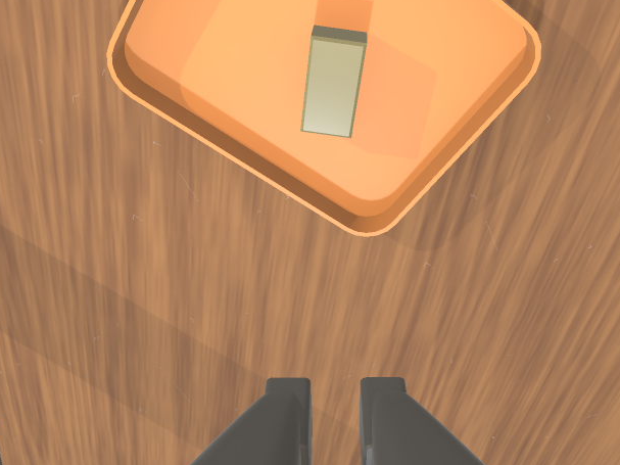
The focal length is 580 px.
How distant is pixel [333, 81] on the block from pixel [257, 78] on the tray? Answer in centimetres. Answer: 4.5 cm
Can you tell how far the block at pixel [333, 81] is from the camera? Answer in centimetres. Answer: 26.8 cm
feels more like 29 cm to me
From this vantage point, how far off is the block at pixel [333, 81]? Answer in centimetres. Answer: 26.8 cm
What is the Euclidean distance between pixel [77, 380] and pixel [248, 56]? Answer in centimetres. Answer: 28.6 cm
